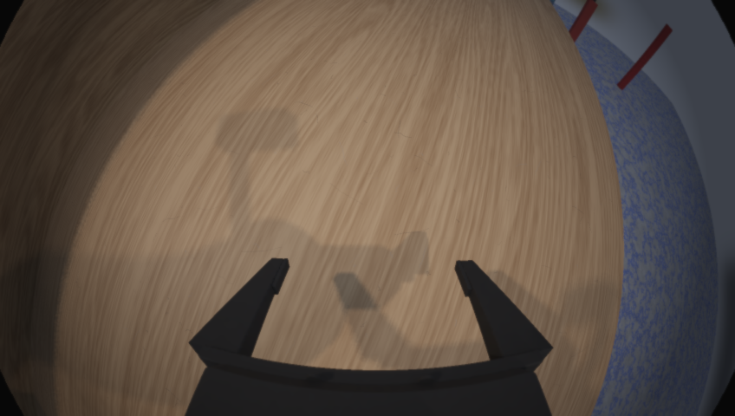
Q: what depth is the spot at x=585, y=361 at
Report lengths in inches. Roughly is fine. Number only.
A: 5
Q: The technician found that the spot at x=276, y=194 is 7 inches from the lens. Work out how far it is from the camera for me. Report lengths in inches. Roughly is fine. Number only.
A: 7
